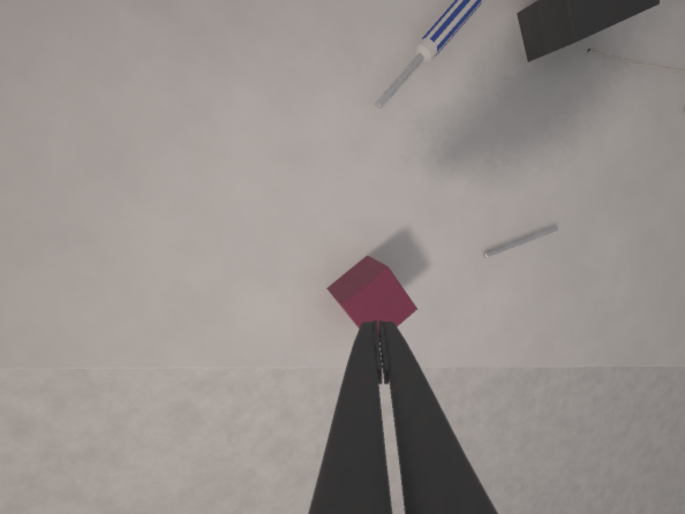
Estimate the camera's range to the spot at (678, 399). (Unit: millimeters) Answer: 1688
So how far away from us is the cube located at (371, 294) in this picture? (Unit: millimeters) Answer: 243
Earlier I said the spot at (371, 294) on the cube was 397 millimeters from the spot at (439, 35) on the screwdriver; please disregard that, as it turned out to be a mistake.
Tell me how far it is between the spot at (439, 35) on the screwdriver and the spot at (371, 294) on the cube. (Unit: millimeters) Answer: 194
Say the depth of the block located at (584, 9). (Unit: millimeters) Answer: 245
